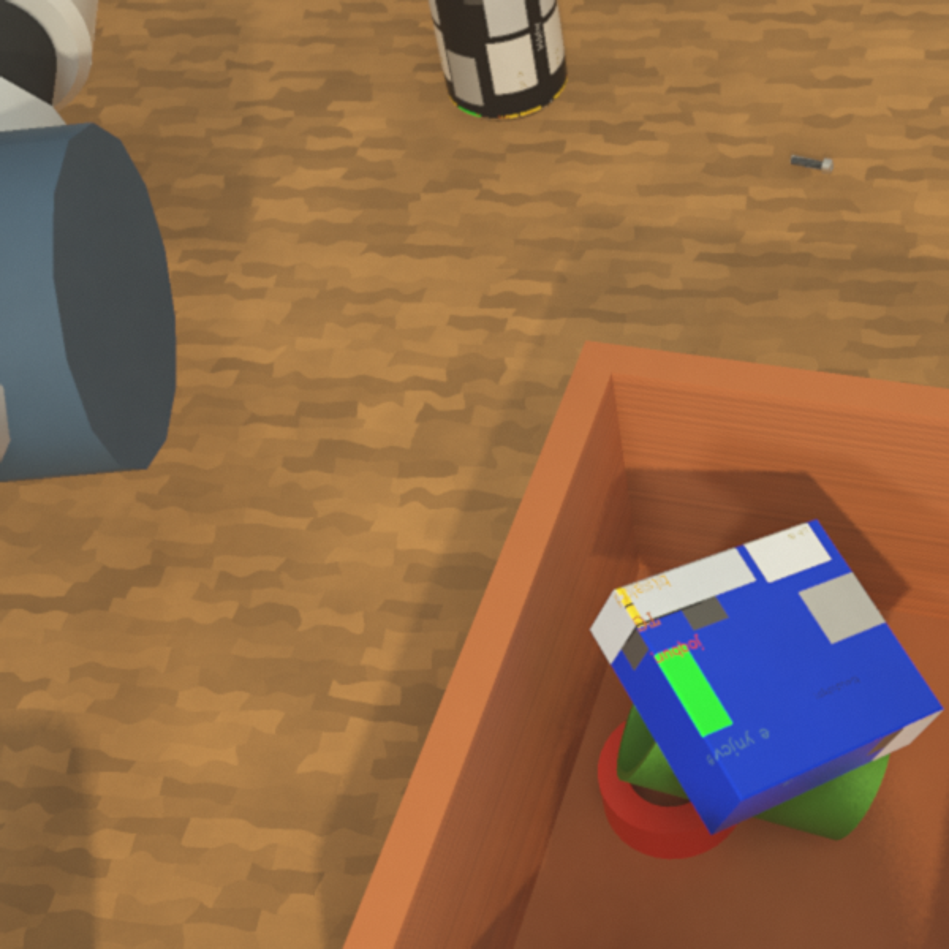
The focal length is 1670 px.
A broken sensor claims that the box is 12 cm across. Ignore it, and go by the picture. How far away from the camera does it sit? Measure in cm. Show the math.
Actual span: about 8.6 cm
Endpoints: (650, 731), (870, 603)
Span in the image = sqrt((870 - 650)^2 + (731 - 603)^2) = 255 px
Distance = focal length * actual span / span in the image = 1670 * 8.6 / 255 = 56.3 cm
